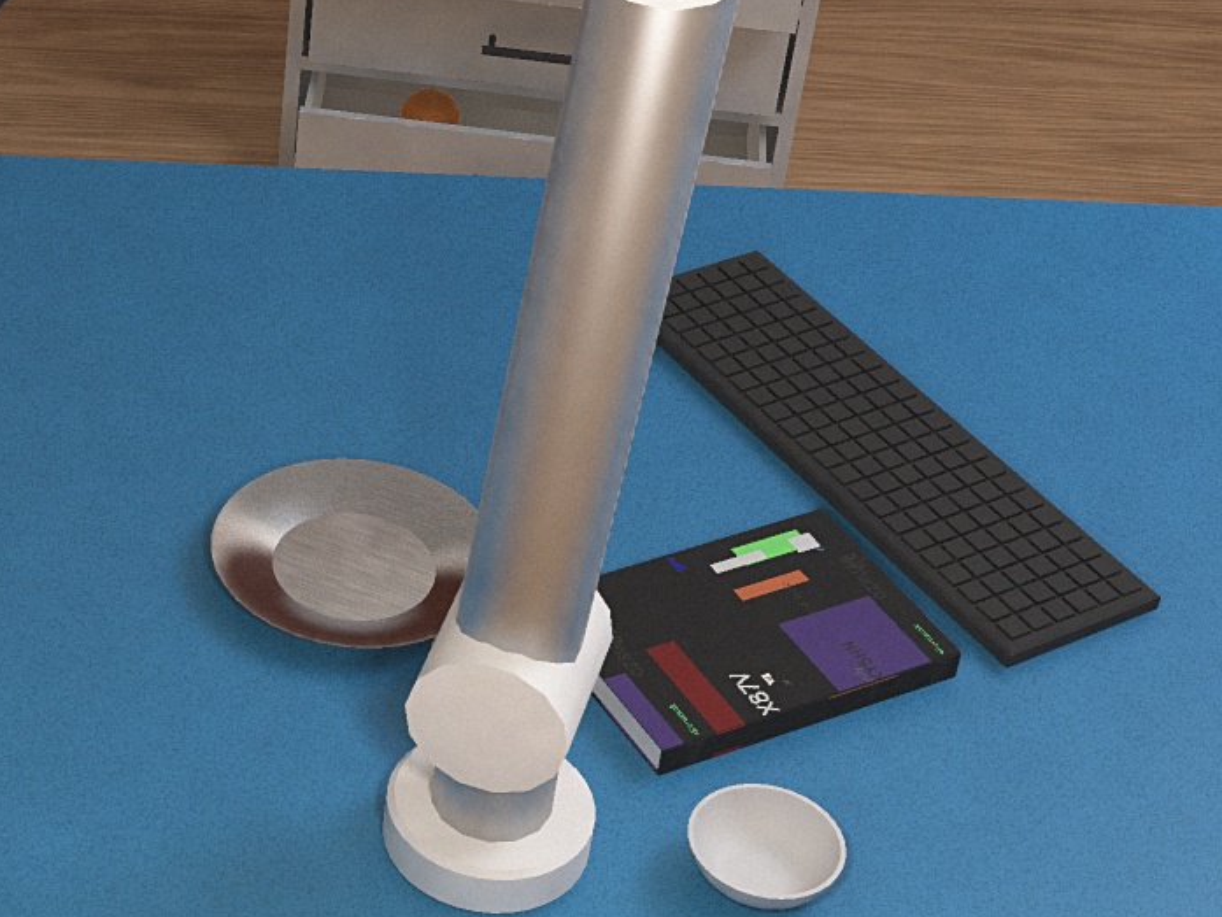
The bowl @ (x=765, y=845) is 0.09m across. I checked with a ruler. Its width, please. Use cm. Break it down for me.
Physical size ≈ 9.0 cm, as given
No estimate is needed, so the answer is 9.0 cm.
